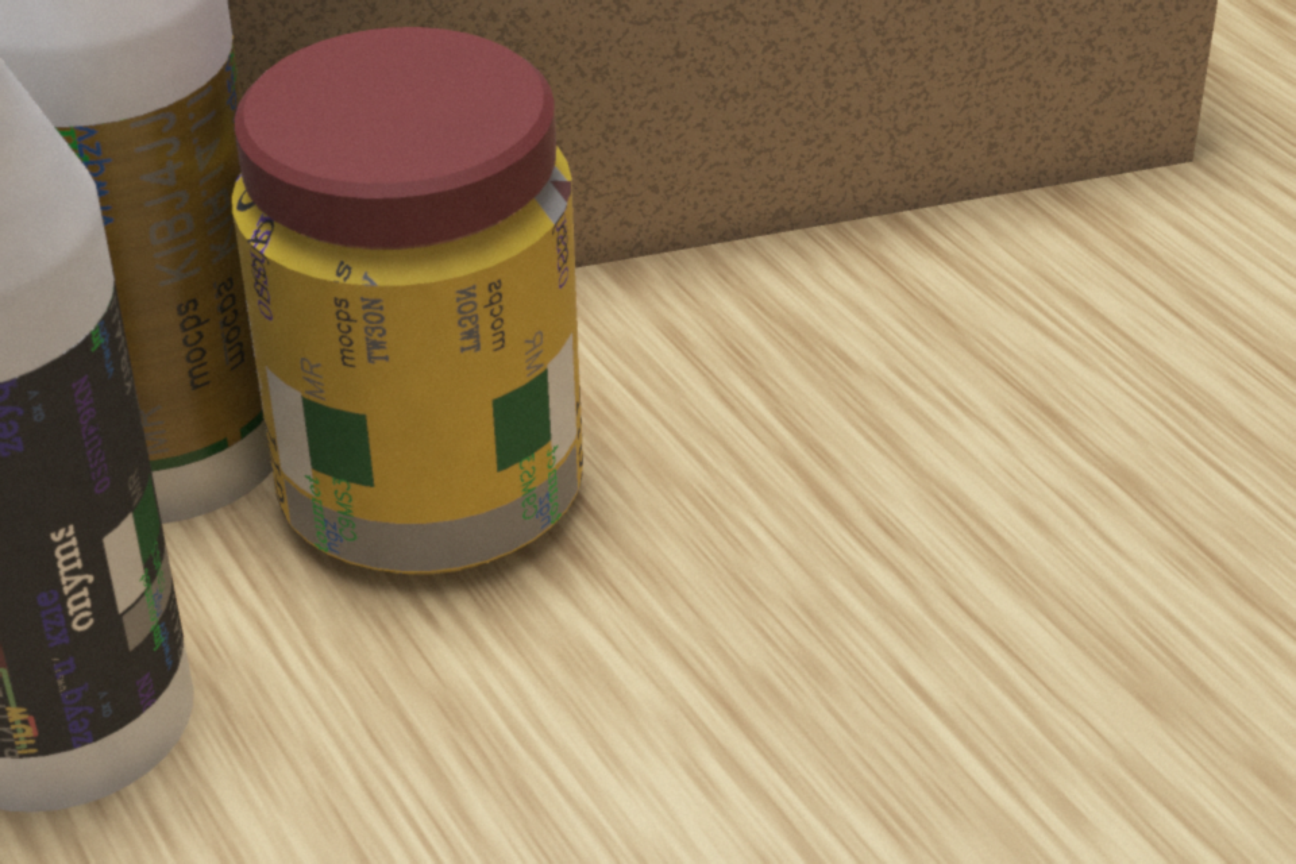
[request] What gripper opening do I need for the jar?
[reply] ~0.07 meters
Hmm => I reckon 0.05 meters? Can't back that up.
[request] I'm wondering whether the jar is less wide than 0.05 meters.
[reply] no
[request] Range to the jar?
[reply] ~0.44 meters
